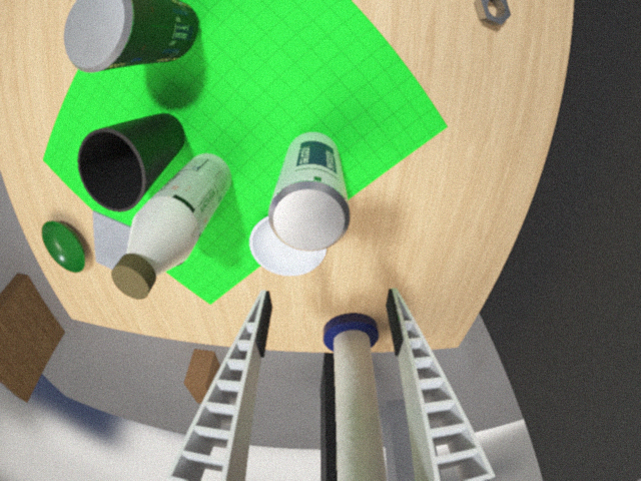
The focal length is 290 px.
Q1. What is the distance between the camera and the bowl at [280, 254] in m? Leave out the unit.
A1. 0.362

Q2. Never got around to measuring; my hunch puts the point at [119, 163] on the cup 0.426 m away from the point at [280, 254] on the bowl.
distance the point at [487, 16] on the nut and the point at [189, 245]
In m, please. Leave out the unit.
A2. 0.338

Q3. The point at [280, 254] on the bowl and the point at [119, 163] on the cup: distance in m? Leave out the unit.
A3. 0.217

